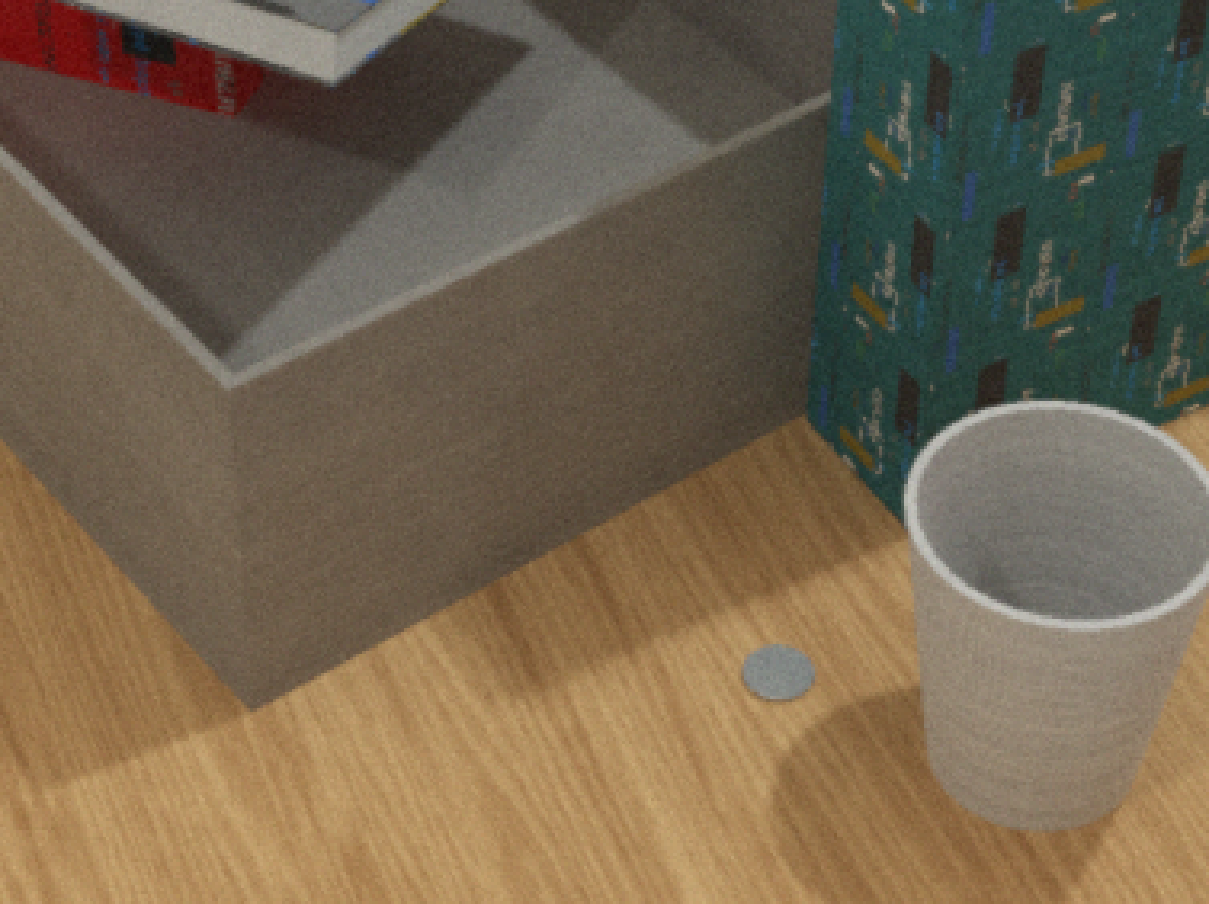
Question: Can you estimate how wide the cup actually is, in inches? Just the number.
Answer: 2.8

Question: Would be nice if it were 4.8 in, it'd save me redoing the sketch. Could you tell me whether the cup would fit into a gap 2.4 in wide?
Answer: No

